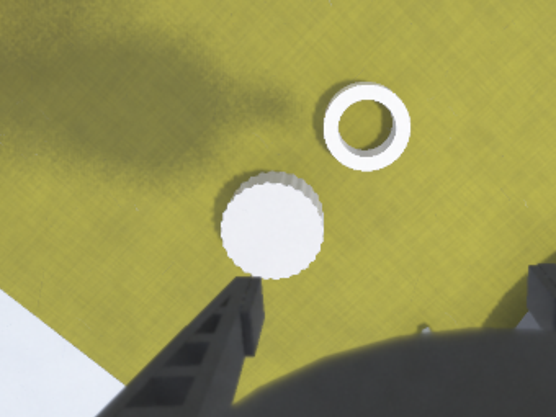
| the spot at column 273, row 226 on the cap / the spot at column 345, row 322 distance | 0.089 m |
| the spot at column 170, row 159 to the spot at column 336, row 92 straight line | 0.104 m |
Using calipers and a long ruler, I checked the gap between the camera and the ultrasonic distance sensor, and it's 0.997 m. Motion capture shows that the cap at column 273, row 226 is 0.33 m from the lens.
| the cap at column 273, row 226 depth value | 0.33 m |
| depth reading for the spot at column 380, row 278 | 0.363 m |
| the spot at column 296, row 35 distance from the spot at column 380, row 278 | 0.157 m |
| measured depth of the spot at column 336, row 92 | 0.33 m |
